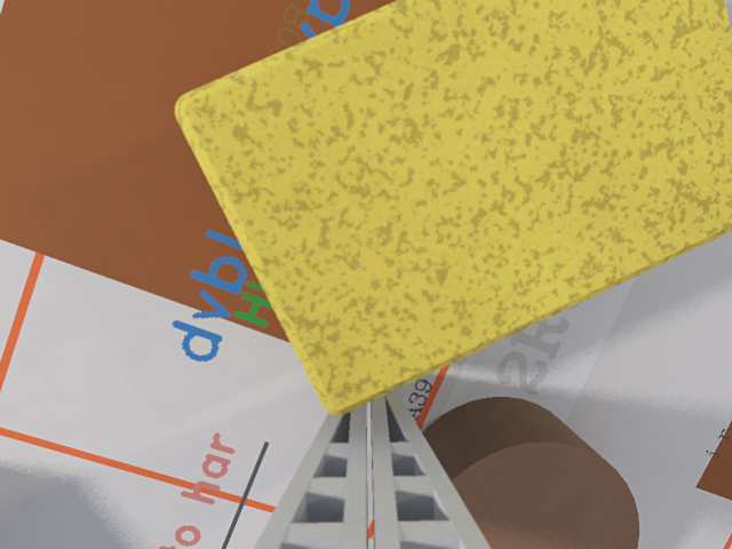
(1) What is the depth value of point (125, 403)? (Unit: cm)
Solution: about 10.3 cm
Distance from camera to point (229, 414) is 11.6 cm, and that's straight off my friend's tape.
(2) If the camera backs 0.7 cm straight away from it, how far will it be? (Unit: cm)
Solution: 12.3 cm
